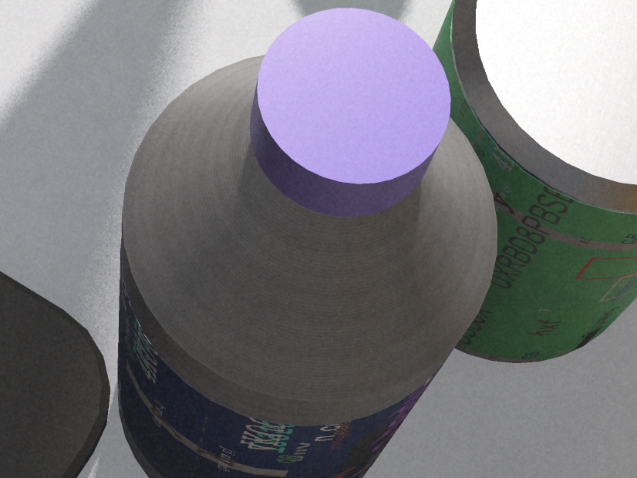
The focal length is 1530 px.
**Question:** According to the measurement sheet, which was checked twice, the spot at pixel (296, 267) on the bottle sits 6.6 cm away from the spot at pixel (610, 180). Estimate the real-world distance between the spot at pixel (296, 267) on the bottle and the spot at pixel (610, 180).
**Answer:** 6.6 cm

